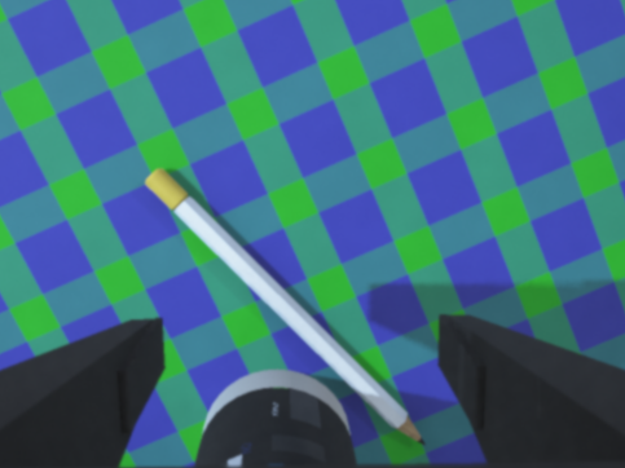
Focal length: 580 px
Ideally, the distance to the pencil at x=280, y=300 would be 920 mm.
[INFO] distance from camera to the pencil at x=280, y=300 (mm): 211
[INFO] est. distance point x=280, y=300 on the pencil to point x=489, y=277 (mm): 80
